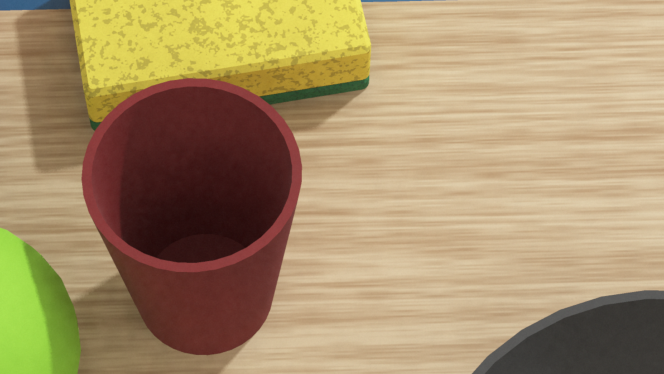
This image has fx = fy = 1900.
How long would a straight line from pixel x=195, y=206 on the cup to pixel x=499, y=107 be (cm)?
12

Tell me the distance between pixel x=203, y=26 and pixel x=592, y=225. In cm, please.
15.3

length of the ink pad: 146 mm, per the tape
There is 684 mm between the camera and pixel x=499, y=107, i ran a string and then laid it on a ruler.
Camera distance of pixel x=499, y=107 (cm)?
68.4

